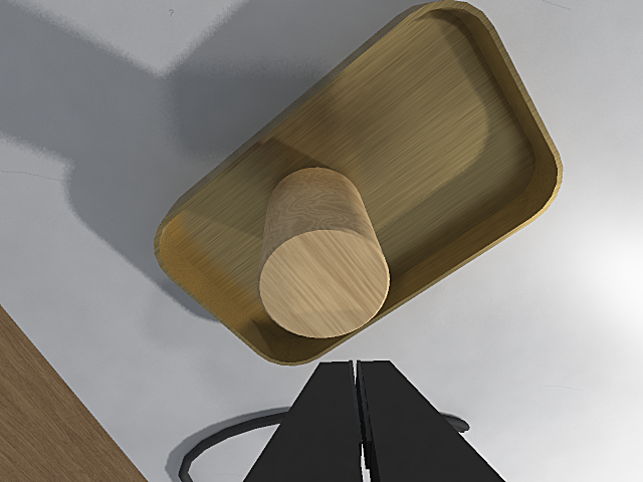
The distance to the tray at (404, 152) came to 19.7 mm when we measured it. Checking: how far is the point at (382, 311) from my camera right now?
Its depth is about 21.6 centimeters.
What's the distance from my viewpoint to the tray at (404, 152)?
About 19.7 centimeters, going by the photo. Is 19.7 mm a typo?
